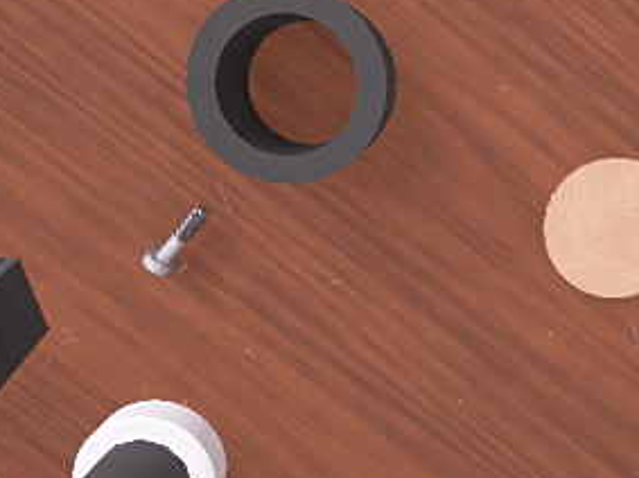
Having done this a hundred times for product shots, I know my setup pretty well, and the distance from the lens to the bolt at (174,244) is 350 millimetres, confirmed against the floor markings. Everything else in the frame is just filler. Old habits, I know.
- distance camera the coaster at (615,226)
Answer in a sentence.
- The camera sees the coaster at (615,226) at a depth of 296 millimetres.
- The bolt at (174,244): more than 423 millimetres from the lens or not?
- No
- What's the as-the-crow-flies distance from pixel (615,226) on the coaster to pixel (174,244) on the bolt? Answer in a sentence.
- A string stretched from pixel (615,226) on the coaster to pixel (174,244) on the bolt would measure 248 millimetres.
